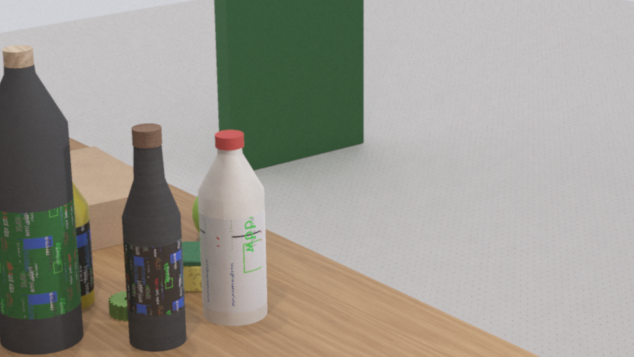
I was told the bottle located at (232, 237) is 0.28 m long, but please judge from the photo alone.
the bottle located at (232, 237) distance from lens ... 1.56 m
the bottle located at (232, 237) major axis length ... 0.21 m
